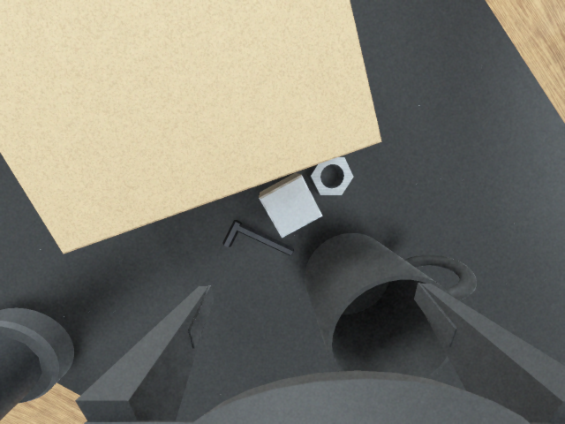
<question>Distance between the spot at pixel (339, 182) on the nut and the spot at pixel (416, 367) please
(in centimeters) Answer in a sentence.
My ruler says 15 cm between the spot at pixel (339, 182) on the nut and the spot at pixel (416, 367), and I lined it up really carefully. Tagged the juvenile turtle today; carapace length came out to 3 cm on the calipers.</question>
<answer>From the spot at pixel (339, 182) on the nut to the spot at pixel (416, 367) it is 15 centimetres.</answer>
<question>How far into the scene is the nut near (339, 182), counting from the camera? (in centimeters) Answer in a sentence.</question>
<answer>Measured from the camera, the nut near (339, 182) is 19.6 centimetres away.</answer>
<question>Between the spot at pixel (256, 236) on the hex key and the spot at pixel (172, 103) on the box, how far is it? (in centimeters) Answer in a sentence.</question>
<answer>The vector from the spot at pixel (172, 103) on the box to the spot at pixel (256, 236) on the hex key has a length of 12.5 centimetres.</answer>
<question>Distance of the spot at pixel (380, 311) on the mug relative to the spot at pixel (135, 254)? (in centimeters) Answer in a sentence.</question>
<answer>The 3D distance between the spot at pixel (380, 311) on the mug and the spot at pixel (135, 254) comes to 23.9 centimetres.</answer>
